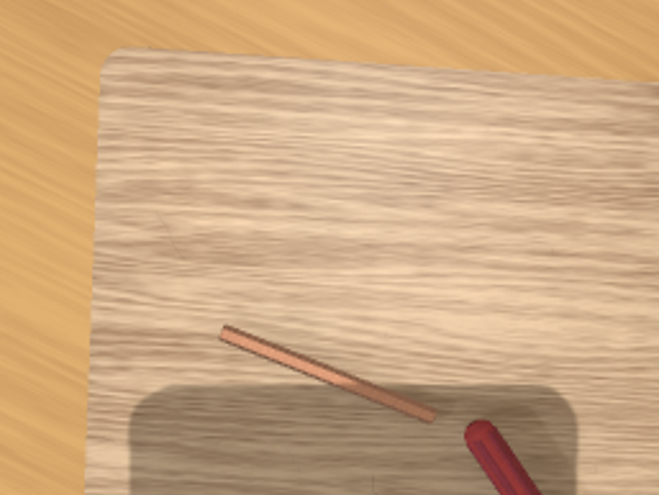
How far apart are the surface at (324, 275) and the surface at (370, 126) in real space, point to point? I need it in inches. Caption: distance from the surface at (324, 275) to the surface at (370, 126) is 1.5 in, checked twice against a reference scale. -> According to the information above, 1.5 in.
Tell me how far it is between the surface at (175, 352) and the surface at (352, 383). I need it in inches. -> It comes to 1.8 in.
